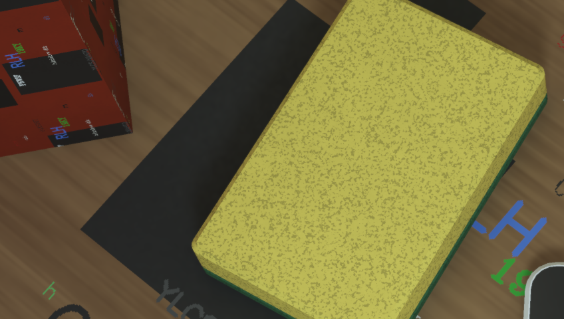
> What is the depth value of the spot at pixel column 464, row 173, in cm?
75.7
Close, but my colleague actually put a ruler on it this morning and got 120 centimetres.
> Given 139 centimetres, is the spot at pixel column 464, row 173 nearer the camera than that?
Yes.
